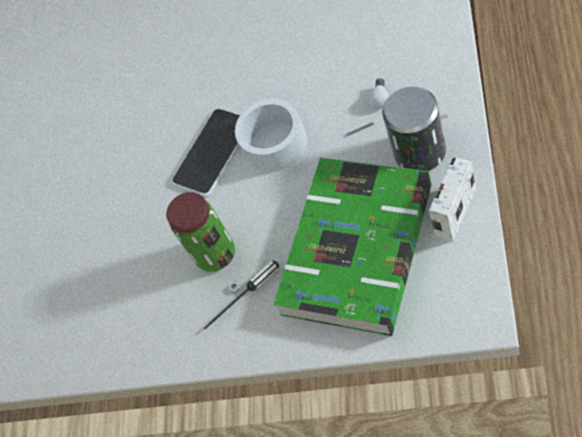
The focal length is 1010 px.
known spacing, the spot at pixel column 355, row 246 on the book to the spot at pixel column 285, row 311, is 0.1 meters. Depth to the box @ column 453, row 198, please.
That's 1.022 meters.
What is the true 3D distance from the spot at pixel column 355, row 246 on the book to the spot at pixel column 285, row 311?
Straight line: 0.1 meters.
